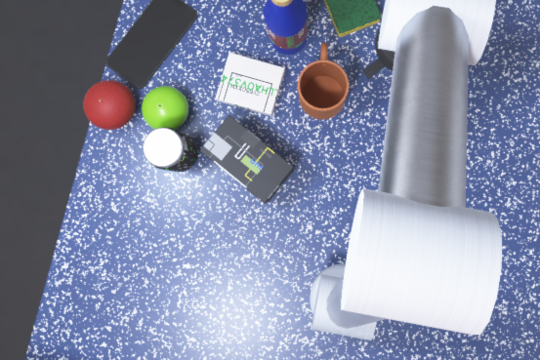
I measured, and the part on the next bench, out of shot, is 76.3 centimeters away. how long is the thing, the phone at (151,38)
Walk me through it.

Depth ≈ 102.1 cm
Opposite edges: (122, 77), (181, 0)
Size in pixels = sqrt((181 - 122)^2 + (77 - 0)^2) = 97 px
Focal length ≈ 640 px
True size = depth * size in pixels / focal length = 102.1 * 97 / 640 = 15.5 cm
